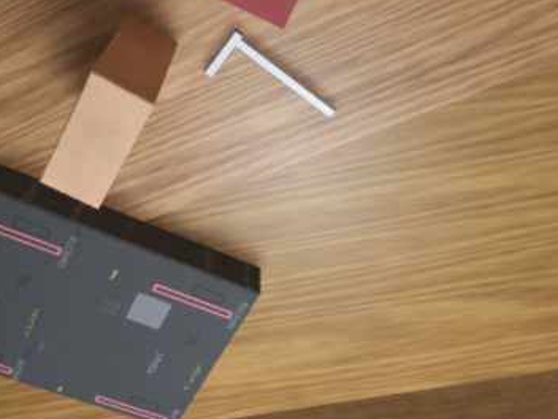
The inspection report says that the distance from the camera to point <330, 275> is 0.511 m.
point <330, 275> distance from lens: 0.511 m
